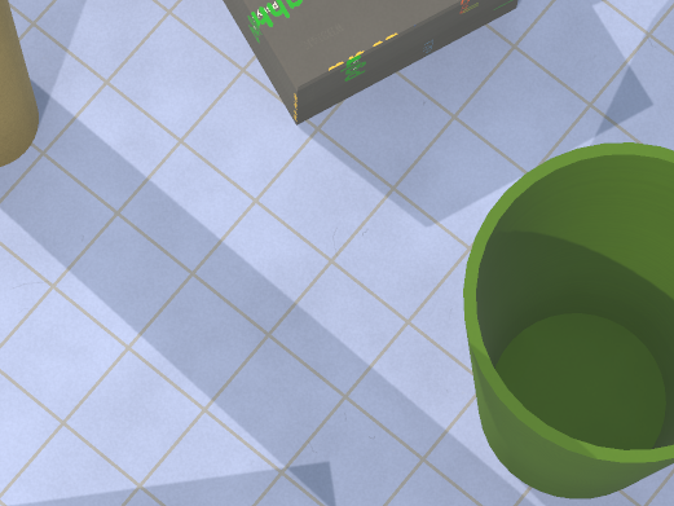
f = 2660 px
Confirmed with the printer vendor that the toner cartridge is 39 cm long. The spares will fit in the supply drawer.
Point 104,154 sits 74.8 cm from the camera.
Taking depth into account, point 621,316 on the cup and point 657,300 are 2.4 cm apart.
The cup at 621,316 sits 72.8 cm from the camera.
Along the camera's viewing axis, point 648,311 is 71.4 cm out.
